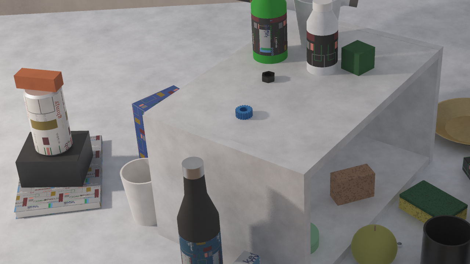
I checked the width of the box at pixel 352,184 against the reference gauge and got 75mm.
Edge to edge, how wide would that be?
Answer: No need to estimate: it's 75mm.
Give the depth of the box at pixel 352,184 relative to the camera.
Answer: The camera is 1340mm from the box at pixel 352,184.
